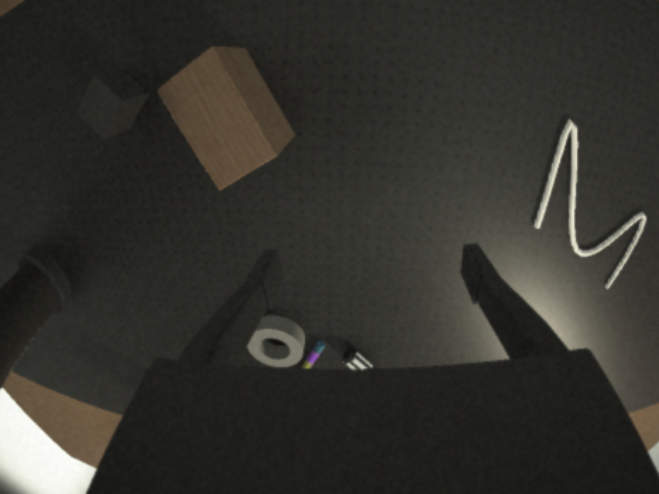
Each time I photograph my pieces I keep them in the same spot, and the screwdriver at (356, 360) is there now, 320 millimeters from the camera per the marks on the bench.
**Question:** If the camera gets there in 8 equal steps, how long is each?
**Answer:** 40 millimeters

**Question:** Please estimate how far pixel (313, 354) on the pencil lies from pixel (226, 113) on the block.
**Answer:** about 248 millimeters

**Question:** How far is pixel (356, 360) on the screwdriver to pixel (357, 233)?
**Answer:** about 136 millimeters

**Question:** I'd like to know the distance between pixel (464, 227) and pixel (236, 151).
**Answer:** about 181 millimeters

